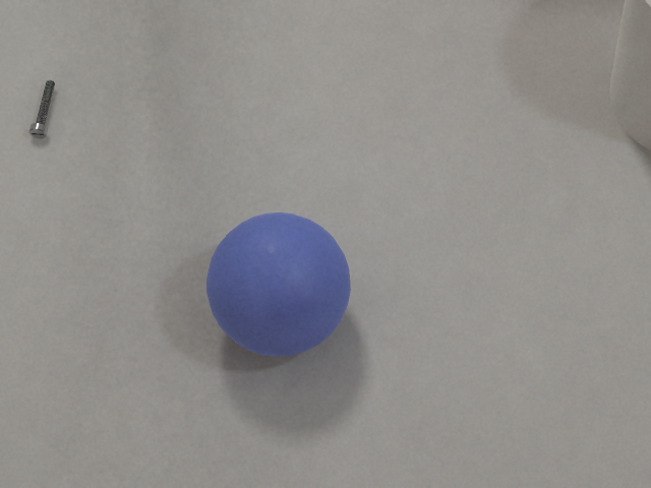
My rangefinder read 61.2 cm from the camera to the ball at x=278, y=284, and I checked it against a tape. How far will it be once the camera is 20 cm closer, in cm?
41.2 cm.
